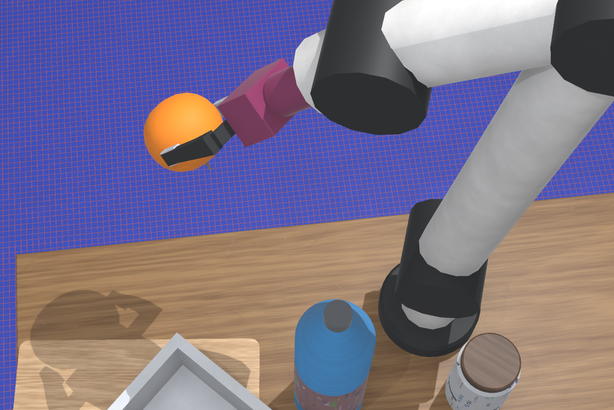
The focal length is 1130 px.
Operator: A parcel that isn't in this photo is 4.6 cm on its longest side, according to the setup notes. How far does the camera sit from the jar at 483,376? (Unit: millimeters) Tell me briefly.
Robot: Its depth is about 1306 millimeters.
